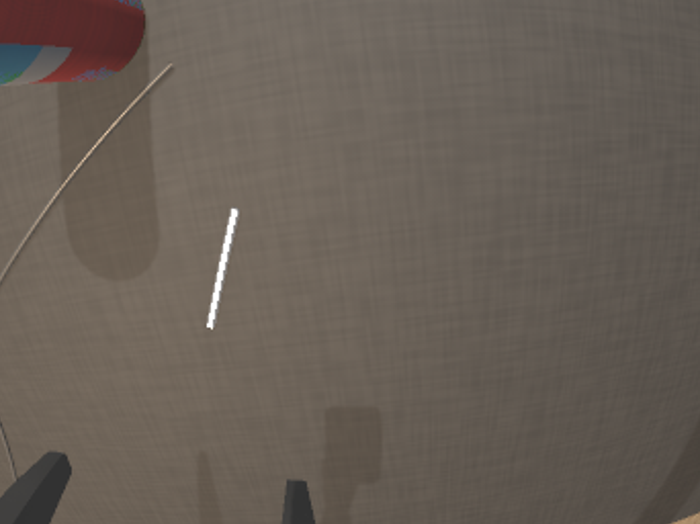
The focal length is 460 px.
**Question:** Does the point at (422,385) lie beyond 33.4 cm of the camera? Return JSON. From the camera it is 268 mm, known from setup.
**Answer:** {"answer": false}

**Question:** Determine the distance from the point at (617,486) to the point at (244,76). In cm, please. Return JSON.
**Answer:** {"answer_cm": 40.9}

